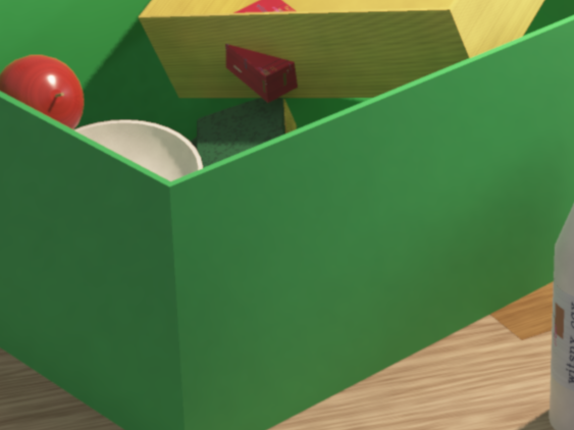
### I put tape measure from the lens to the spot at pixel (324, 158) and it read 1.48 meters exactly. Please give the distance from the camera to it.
1.48 meters.

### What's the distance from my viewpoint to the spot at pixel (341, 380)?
1.57 meters.

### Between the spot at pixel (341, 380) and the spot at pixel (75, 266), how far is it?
0.21 meters.

